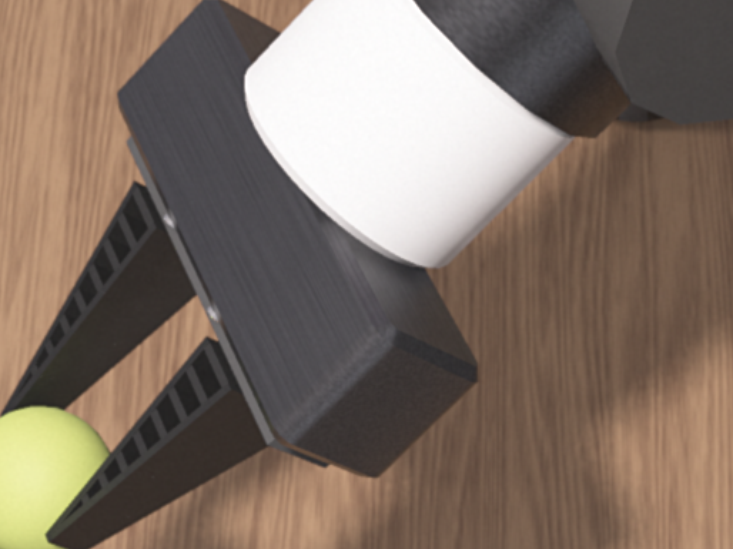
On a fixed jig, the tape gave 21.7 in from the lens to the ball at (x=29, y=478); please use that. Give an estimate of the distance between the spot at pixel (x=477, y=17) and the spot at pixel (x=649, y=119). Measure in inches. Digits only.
14.4
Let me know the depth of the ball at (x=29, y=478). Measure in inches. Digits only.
21.7
